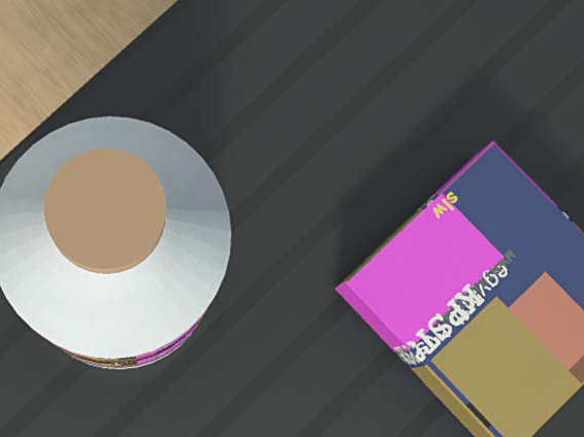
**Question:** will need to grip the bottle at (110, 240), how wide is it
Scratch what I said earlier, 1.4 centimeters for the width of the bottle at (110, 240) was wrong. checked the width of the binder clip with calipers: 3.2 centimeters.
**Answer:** 6.7 centimeters

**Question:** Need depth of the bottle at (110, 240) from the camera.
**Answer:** 33.8 centimeters

